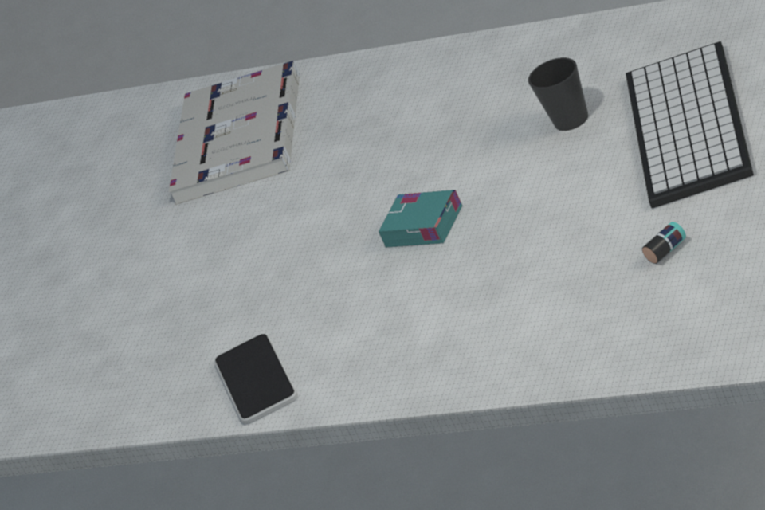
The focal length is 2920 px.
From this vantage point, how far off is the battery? 344 cm
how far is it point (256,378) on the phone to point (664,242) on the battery 52 cm
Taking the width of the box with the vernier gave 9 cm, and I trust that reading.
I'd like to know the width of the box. 9 cm
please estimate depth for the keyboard 352 cm
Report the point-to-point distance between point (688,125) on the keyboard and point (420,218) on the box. 34 cm
